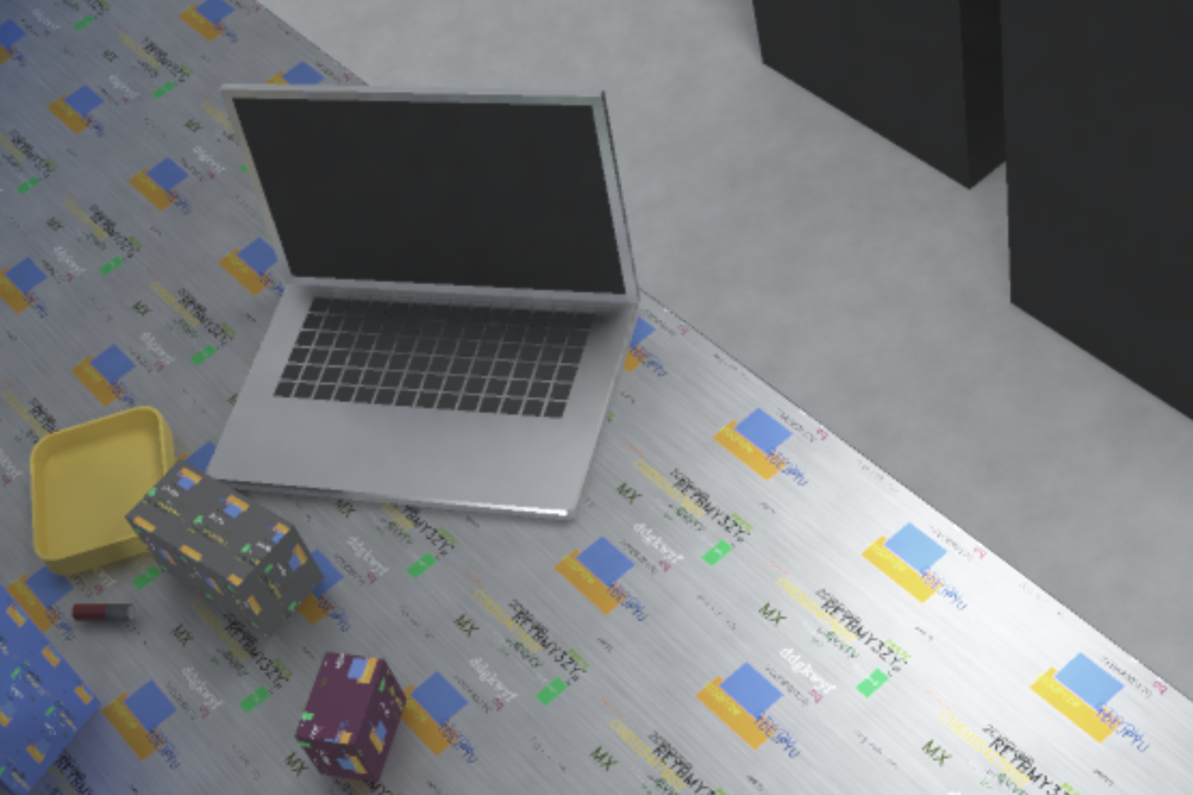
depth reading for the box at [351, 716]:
1.36 m
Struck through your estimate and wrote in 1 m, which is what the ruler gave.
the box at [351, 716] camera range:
1 m
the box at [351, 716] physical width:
0.05 m
